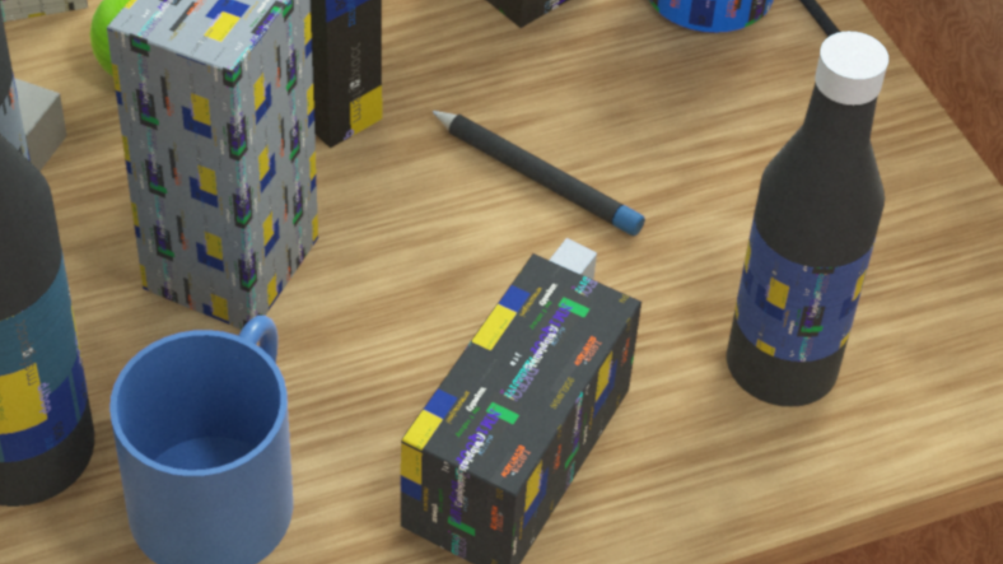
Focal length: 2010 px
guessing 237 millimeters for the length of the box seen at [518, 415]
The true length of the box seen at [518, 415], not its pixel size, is 153 millimeters.
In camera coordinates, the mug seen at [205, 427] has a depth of 1039 millimeters.
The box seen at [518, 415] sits 964 millimeters from the camera.
